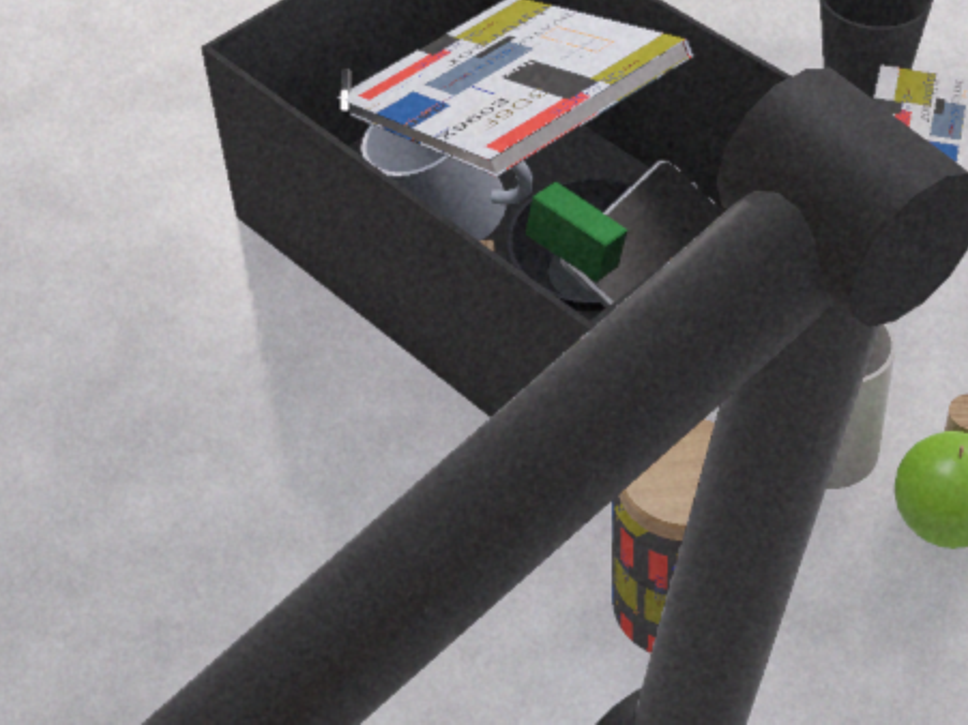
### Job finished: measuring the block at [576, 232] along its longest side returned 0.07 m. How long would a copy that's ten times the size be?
0.7 m

